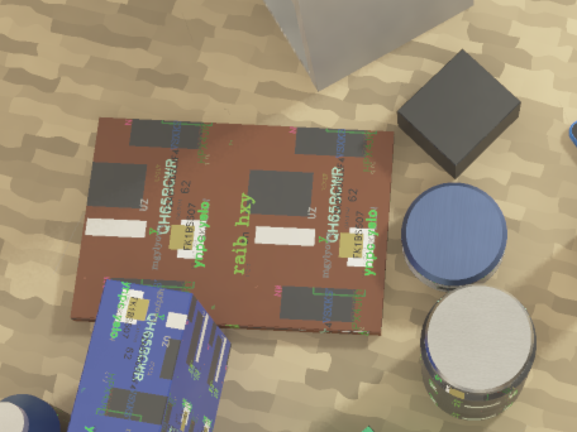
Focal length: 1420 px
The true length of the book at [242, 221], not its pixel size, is 9.7 inches.
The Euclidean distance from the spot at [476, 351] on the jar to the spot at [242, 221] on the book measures 10.2 inches.
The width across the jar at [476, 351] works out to 3.1 inches.
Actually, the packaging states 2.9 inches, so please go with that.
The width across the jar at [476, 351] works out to 2.9 inches.
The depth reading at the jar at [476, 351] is 36.2 inches.
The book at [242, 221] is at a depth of 42 inches.
